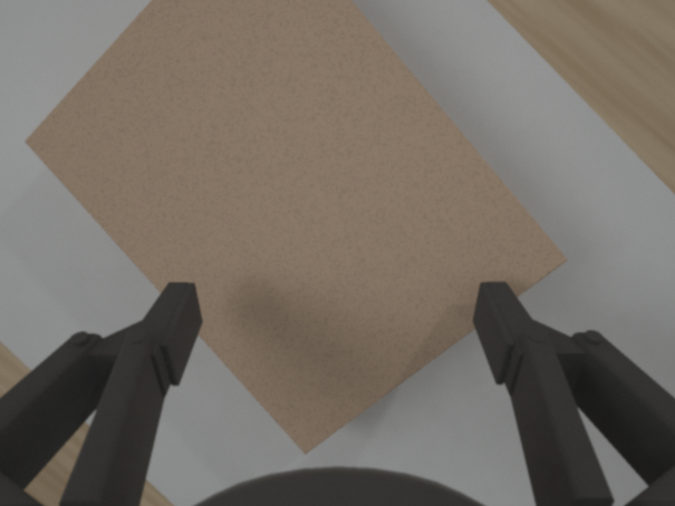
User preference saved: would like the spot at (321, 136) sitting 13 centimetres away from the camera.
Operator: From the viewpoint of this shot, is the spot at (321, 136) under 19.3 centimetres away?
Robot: Yes
